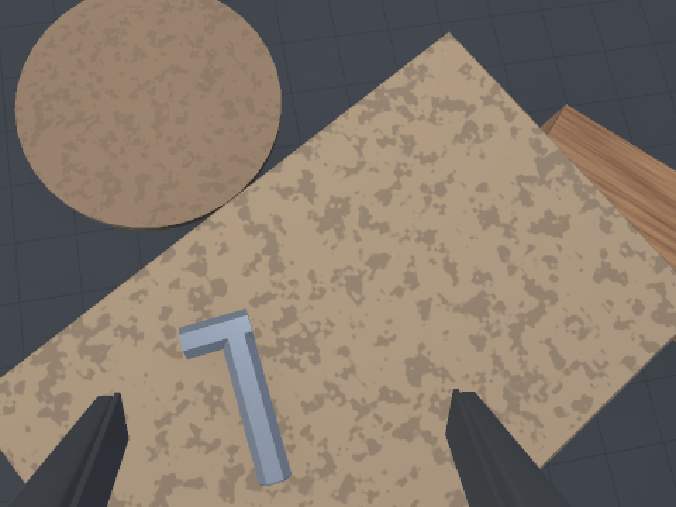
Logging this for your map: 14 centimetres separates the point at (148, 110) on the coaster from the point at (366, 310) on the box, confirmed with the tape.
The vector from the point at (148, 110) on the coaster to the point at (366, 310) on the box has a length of 14 centimetres.
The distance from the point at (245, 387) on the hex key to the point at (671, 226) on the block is 17.6 centimetres.
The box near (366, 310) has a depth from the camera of 14.9 centimetres.
